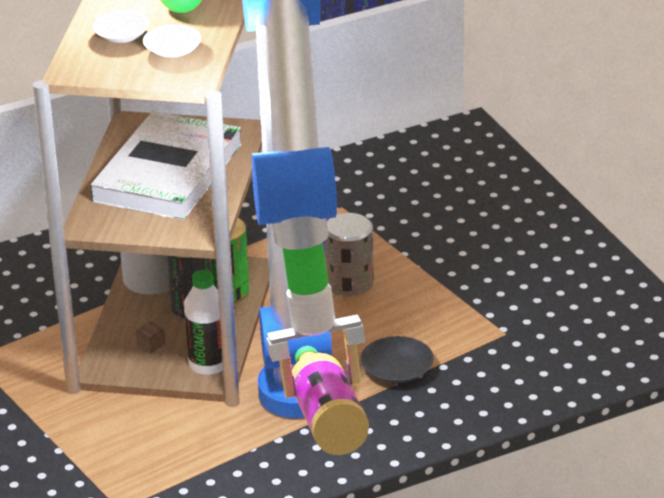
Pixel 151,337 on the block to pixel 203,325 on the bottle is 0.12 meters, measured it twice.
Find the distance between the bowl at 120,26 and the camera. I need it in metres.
3.56 meters.
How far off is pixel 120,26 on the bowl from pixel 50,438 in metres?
0.61 meters.
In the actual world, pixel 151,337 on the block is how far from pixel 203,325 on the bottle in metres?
0.12 meters.
